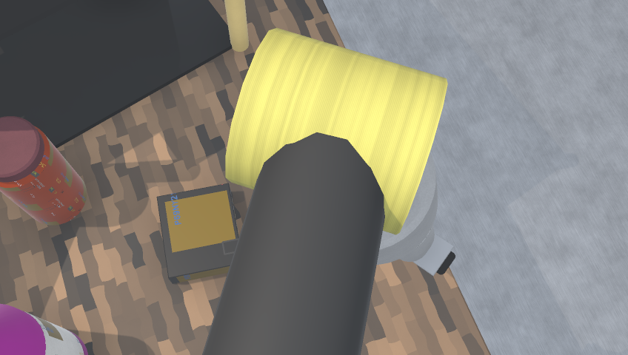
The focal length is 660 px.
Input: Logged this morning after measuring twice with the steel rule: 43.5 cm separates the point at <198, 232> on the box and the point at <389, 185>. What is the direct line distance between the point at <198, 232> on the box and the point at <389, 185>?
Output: The direct distance between the point at <198, 232> on the box and the point at <389, 185> works out to 43.5 cm.
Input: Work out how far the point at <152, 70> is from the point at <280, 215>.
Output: Going straight from the point at <152, 70> to the point at <280, 215> covers 55.1 cm.
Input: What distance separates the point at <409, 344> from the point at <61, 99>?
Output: The straight-line distance between the point at <409, 344> and the point at <61, 99> is 44.4 cm.
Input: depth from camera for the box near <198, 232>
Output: The box near <198, 232> has a depth from the camera of 63.8 cm.
